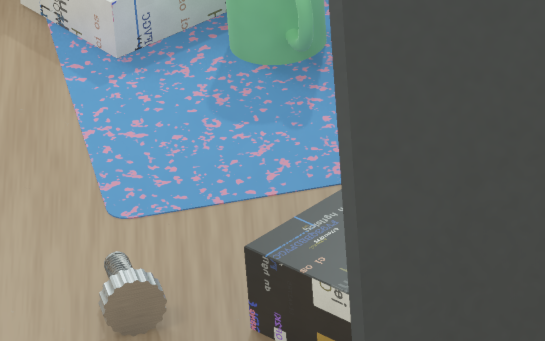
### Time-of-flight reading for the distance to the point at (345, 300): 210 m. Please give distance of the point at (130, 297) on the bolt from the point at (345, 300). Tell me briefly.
About 0.14 m.

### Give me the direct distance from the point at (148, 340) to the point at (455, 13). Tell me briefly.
About 0.55 m apart.

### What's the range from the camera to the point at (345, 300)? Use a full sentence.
About 1.91 m, going by the photo. Is 210 m a typo?

